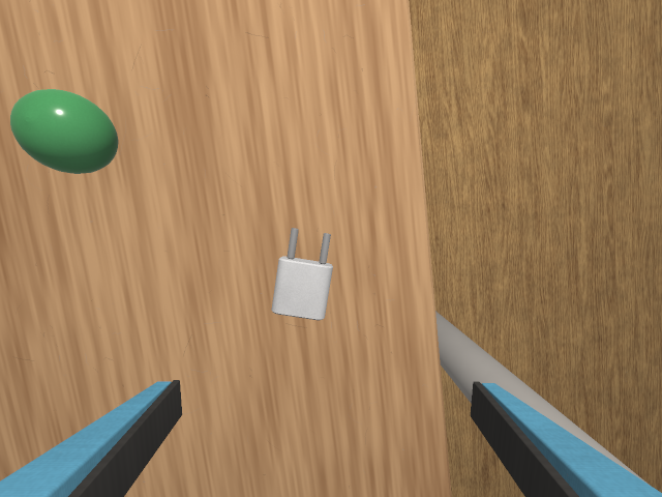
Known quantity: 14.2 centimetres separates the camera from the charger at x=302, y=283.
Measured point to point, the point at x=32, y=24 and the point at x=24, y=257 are 12 centimetres apart.
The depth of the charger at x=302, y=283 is 14.2 centimetres.
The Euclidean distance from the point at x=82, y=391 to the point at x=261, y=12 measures 23 centimetres.
